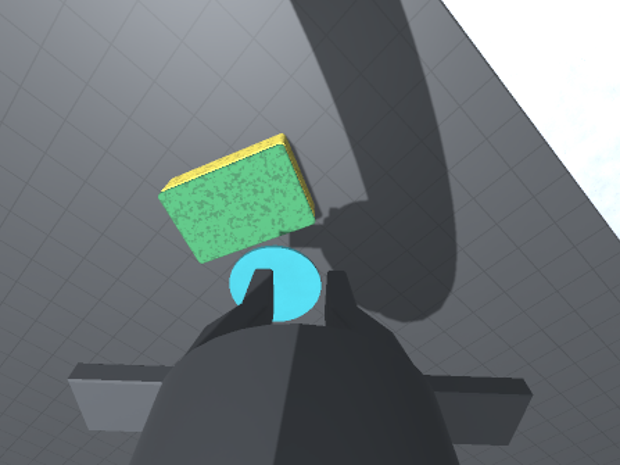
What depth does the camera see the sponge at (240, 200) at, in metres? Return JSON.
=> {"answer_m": 0.287}
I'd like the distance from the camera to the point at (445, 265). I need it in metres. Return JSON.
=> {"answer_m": 0.363}
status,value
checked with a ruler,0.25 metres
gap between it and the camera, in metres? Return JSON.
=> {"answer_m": 0.25}
